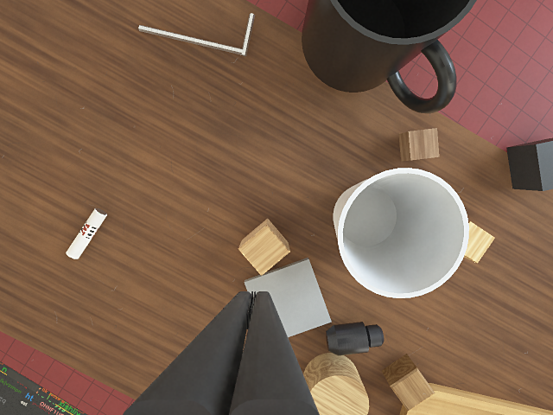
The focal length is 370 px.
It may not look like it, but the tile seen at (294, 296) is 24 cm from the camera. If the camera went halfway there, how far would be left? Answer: 12 cm
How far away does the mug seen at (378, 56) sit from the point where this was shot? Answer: approx. 16.1 cm
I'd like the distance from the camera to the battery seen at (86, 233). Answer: approx. 23.2 cm
